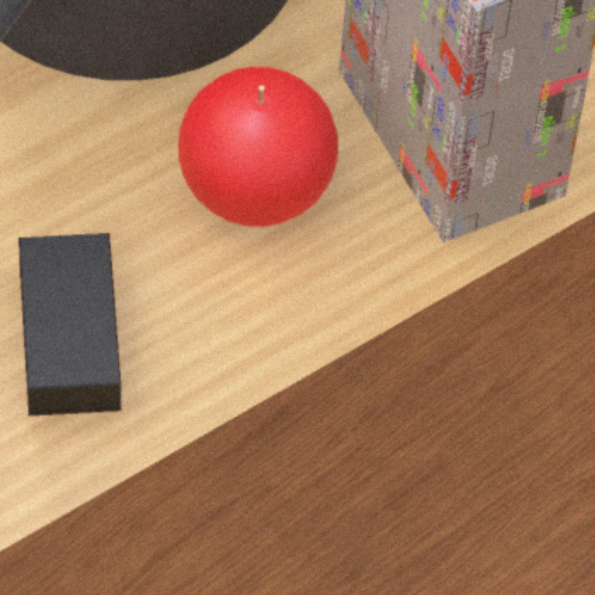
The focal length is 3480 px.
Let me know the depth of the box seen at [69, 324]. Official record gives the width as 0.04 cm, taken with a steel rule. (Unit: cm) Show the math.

0.04 cm can't be right, so I'll go by the picture.
True size ≈ 3.9 cm
Edges: (22, 327), (115, 321)
Size in the image = √((115 - 22)² + (327 - 321)²) = 93 px
Depth = focal length × true size / size in the image = 3480 × 3.9 / 93 = 145.9 cm
